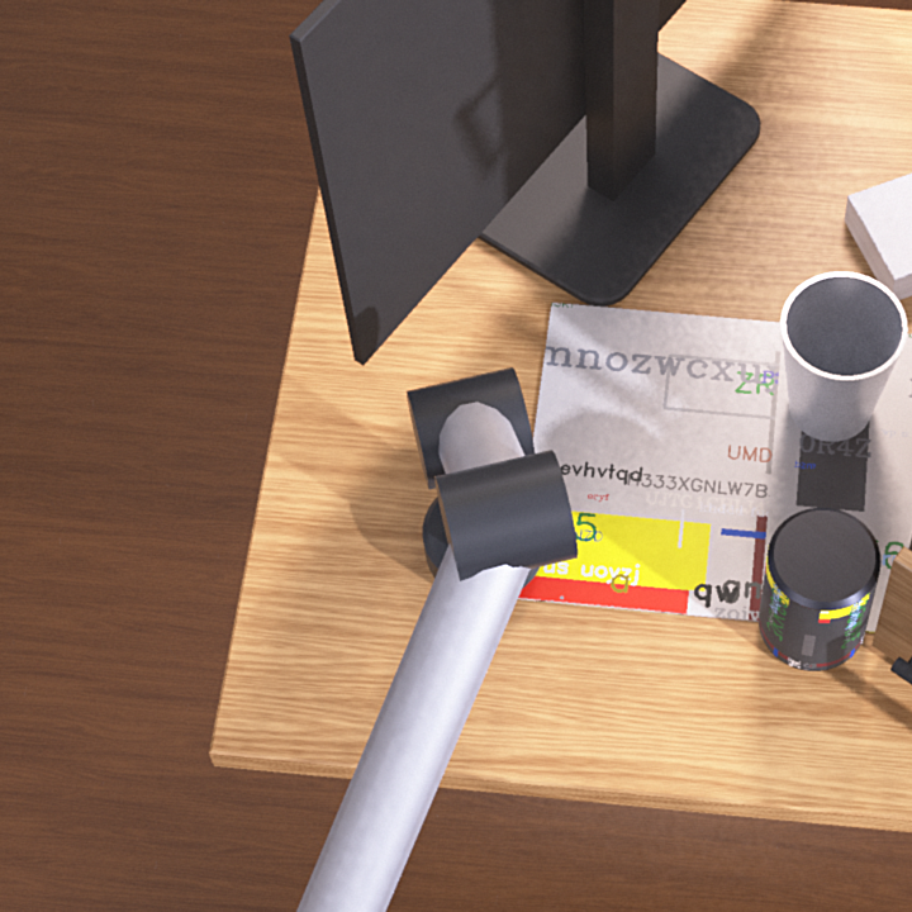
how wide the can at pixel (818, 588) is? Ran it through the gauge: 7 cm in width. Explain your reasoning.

Physical size ≈ 7.0 cm (given)
So the width is 7.0 cm.
